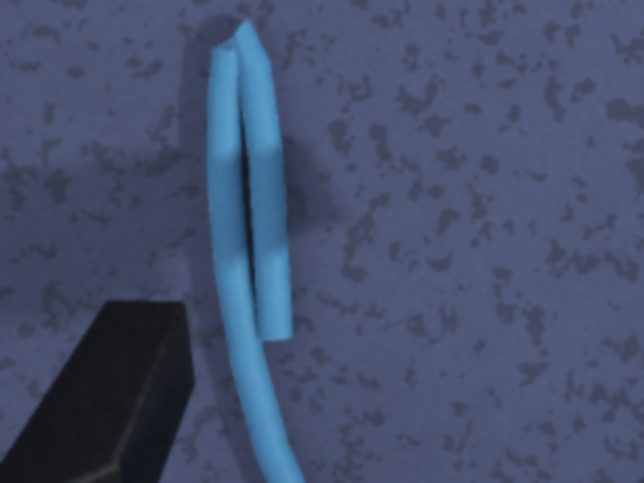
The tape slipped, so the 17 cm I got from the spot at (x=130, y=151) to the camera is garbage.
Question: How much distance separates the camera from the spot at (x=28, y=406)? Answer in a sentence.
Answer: The spot at (x=28, y=406) has a depth from the camera of 21.1 cm.

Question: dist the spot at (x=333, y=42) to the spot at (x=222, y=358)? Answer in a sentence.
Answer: The spot at (x=333, y=42) and the spot at (x=222, y=358) are 5.4 cm apart.

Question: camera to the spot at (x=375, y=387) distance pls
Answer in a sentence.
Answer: The range from the camera to the spot at (x=375, y=387) is 19.9 cm.

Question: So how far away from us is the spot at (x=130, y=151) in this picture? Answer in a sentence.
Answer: The z-distance from the camera to the spot at (x=130, y=151) is 20.4 cm.

